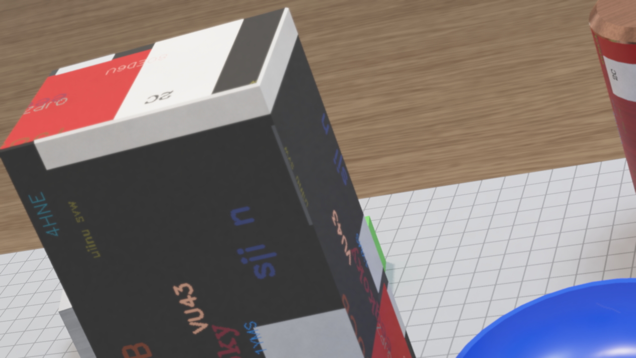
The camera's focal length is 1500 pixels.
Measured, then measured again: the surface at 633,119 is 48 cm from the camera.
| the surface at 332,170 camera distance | 45.1 cm |
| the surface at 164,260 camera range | 43 cm |
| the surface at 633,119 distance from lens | 48 cm |
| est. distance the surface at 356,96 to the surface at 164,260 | 208.4 cm |
